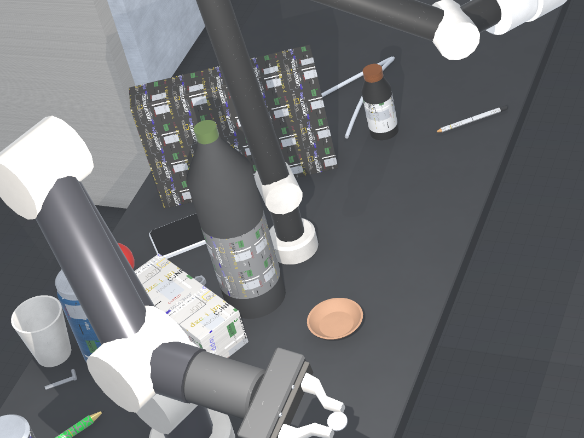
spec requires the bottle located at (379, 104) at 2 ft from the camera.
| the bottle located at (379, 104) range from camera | 7 ft |
